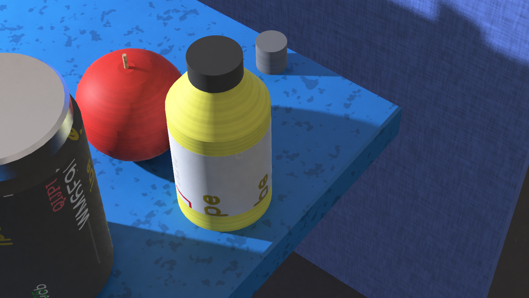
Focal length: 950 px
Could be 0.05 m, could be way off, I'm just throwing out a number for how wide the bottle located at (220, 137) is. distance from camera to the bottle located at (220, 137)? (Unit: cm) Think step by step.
Physical span ~ 5.6 cm
Opposite edges: (168, 134), (270, 132)
Span in the image = sqrt((270 - 168)**2 + (134 - 132)**2) = 102 px
Distance from the camera = focal length * physical span / span in the image = 950 * 5.6 / 102 = 52.2 cm
